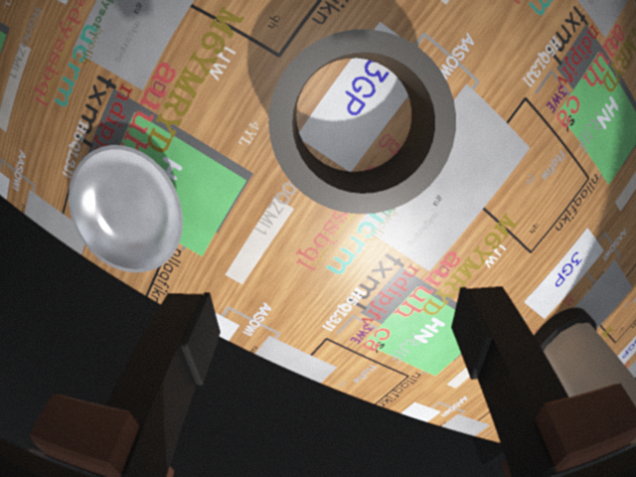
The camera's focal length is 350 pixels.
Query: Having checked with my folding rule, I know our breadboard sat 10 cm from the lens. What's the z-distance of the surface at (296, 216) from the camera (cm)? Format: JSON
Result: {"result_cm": 24.5}
